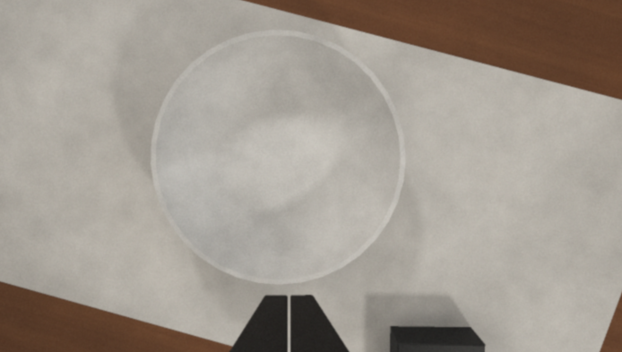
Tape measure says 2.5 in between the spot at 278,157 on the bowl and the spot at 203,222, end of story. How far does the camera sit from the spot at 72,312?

11.1 in

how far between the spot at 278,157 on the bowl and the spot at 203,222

2.5 in

